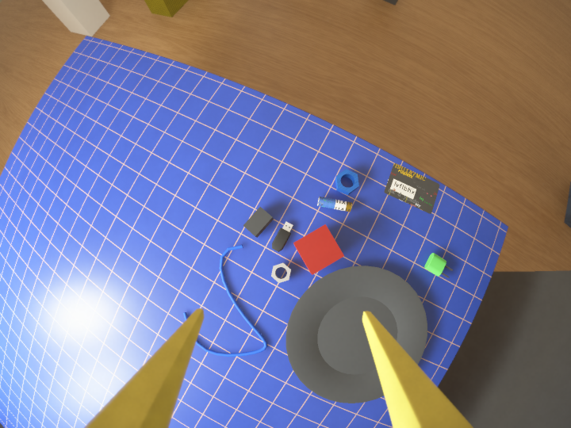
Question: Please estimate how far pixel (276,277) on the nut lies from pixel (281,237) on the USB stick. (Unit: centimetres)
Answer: 6 cm

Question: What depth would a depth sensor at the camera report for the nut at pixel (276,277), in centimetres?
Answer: 41 cm

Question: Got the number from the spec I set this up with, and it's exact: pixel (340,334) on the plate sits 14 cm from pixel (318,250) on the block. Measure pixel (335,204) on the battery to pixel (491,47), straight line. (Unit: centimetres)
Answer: 166 cm

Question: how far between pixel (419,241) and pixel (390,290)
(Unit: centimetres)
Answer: 9 cm

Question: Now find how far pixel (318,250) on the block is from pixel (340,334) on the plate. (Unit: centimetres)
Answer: 14 cm

